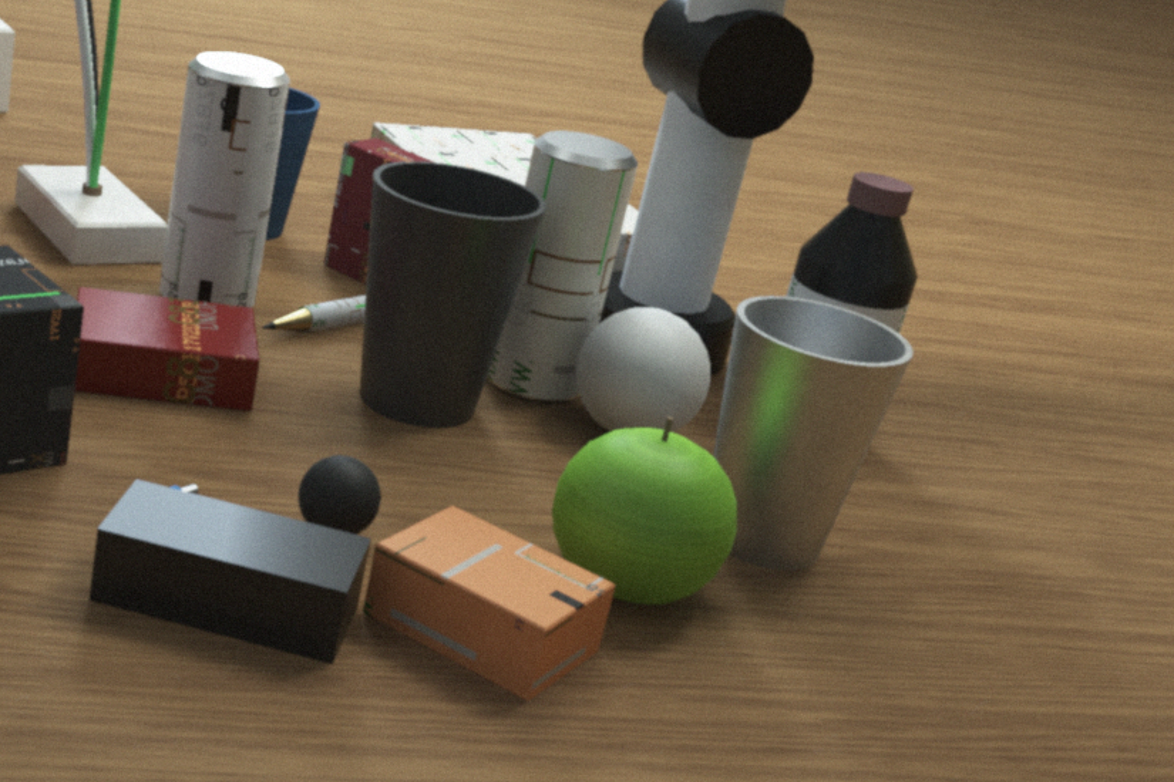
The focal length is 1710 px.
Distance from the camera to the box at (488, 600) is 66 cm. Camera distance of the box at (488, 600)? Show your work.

Depth = 66.0 cm (as stated)
Answer: 66.0 cm
